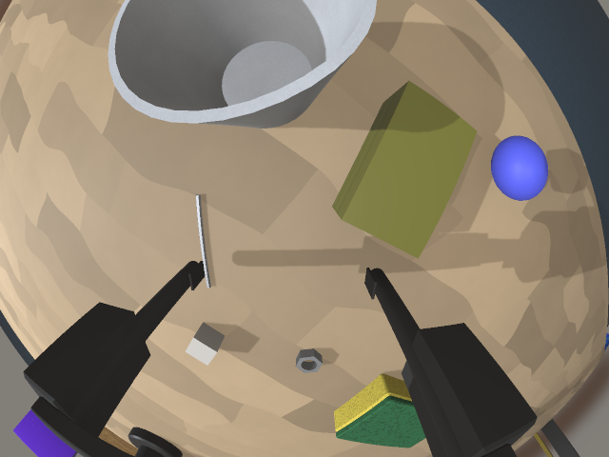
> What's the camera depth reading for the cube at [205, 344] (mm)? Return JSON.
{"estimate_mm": 131}
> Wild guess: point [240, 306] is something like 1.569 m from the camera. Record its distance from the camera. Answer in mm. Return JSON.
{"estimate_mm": 143}
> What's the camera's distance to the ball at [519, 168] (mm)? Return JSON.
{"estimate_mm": 89}
